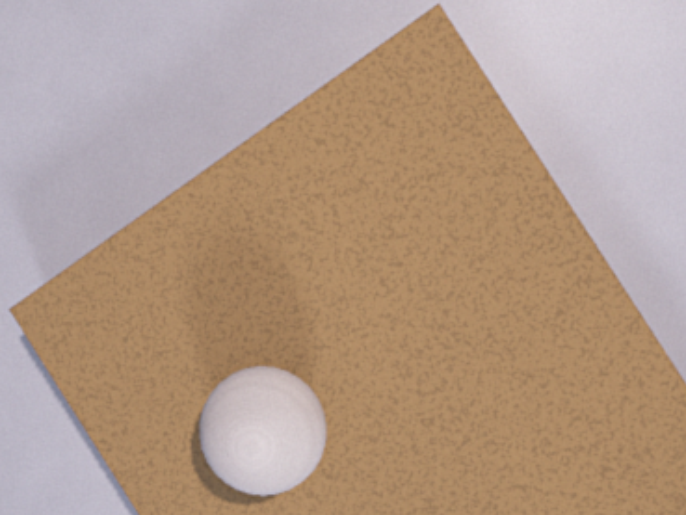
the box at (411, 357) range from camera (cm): 23.8
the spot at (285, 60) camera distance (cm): 27.5
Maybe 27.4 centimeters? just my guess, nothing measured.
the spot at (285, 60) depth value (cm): 27.5
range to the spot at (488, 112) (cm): 23.6
